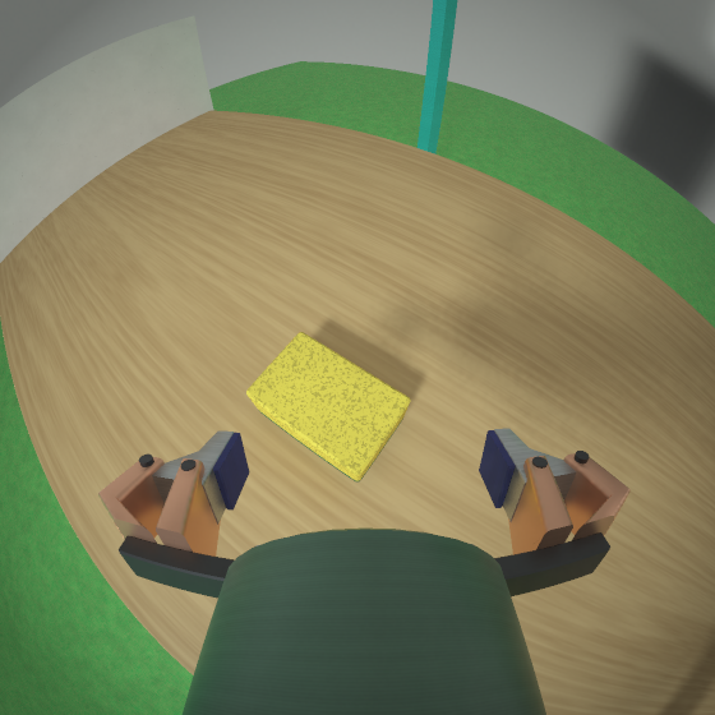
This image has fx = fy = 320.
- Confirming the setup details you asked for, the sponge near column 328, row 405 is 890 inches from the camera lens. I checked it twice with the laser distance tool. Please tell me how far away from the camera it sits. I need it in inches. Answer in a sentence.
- It looks closer to 8.8 inches, so I'd double-check that 890 inches.
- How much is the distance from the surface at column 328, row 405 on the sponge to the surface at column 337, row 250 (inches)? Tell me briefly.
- 8.1 inches or so.
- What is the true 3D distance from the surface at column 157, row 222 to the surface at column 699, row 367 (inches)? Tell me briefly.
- About 33.2 inches, straight-line.
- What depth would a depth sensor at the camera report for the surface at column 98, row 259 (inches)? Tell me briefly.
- 14.6 inches.
